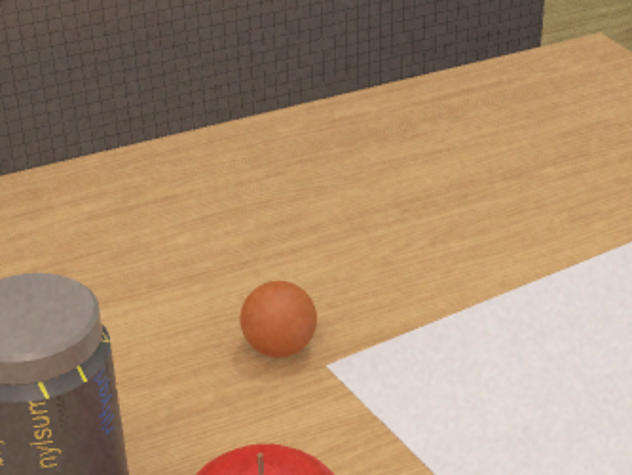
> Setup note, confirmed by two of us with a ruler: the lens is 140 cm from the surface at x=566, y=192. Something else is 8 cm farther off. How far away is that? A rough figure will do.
148 cm
